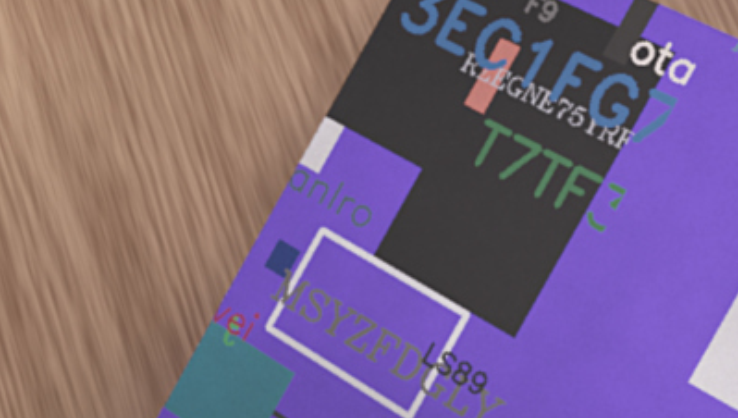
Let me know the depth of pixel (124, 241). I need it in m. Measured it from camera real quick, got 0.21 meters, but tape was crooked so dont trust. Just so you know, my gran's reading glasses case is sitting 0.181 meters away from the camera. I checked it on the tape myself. 0.389 meters
